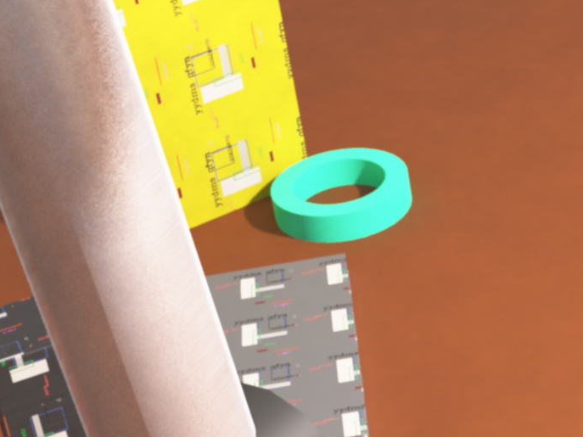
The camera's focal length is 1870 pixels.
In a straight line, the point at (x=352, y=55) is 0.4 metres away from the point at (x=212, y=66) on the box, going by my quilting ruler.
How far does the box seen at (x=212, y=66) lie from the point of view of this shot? about 1.866 metres
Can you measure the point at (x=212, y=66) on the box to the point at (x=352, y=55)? 0.4 metres
